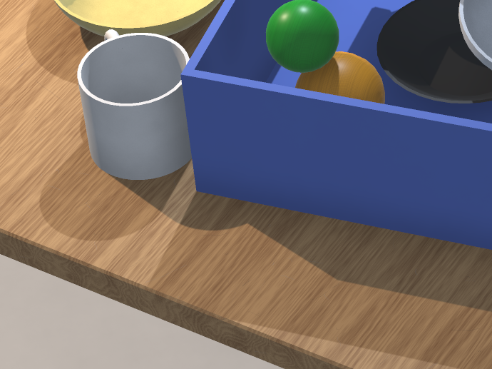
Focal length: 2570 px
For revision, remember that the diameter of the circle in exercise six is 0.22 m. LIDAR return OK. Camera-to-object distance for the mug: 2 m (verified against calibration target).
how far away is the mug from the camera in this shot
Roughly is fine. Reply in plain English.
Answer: The scene depth at the mug is 2 m.
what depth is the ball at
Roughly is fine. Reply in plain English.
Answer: Relative to the camera, the ball sits at a depth of 2 m.
